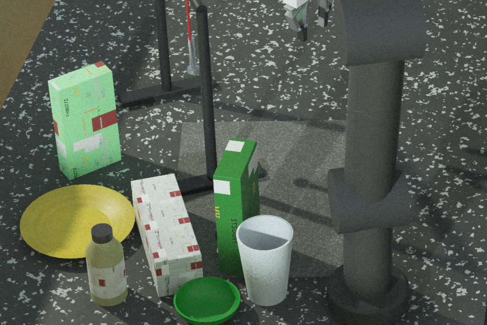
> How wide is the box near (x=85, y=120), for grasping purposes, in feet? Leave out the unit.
0.3
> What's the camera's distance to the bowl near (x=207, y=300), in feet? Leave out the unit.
8
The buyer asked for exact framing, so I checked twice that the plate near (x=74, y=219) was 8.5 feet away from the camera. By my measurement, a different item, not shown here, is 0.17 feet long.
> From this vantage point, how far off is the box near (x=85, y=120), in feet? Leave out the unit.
8.6
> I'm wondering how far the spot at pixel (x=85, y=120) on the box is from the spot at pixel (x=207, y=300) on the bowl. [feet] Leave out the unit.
1.2
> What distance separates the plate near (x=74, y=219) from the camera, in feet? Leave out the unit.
8.5
